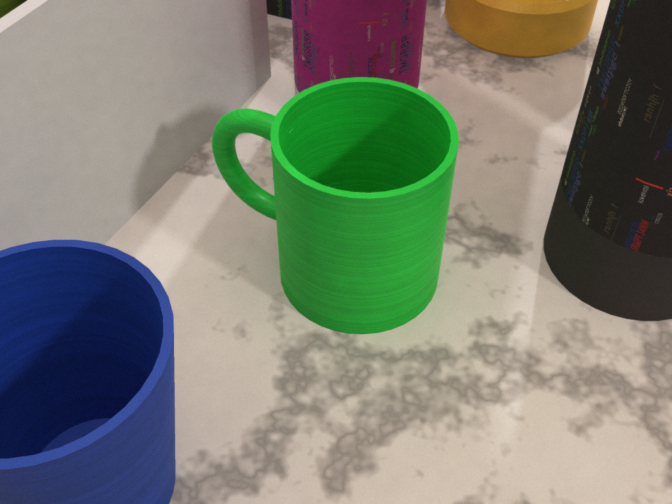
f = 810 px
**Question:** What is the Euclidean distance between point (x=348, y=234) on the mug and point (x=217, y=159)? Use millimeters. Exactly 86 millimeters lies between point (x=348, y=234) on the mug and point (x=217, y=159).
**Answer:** 86 millimeters

